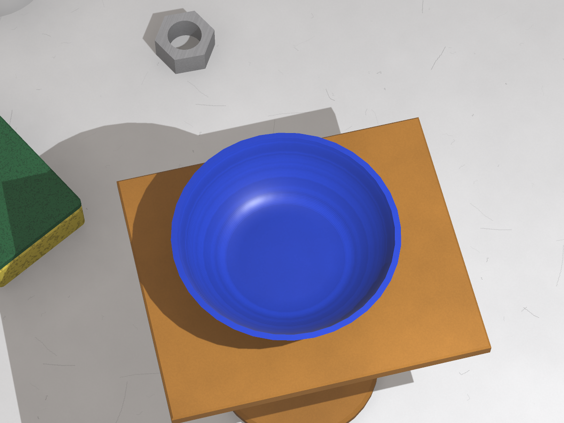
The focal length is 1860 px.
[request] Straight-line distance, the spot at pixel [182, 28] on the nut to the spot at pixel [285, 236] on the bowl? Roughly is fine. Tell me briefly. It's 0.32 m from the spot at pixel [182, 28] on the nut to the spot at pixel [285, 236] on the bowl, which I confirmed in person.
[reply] 0.32 m
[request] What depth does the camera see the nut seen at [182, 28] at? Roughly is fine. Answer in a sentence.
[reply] The camera is 1.45 m from the nut seen at [182, 28].
